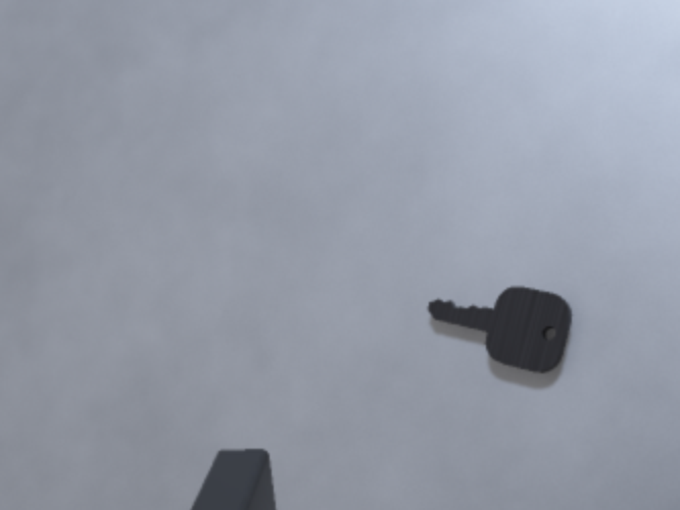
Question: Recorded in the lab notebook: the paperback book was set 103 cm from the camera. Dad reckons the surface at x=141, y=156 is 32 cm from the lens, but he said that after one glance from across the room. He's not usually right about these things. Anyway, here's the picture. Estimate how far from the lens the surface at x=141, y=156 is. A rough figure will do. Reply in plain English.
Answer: Maybe 36 cm.

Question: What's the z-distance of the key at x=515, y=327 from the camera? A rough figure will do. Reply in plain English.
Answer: About 26 cm.

